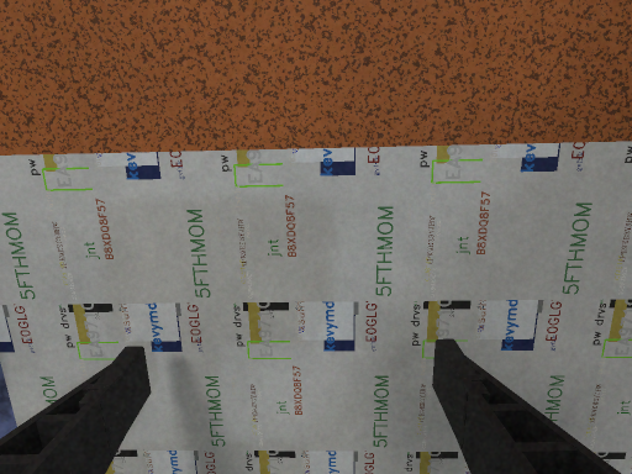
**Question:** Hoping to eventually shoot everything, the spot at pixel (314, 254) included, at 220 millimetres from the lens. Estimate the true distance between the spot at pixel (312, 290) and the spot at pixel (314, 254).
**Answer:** 15 millimetres

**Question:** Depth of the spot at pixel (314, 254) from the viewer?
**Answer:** 159 millimetres

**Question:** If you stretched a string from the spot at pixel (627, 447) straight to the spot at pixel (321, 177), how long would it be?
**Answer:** 182 millimetres

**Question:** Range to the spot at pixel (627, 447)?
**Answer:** 178 millimetres

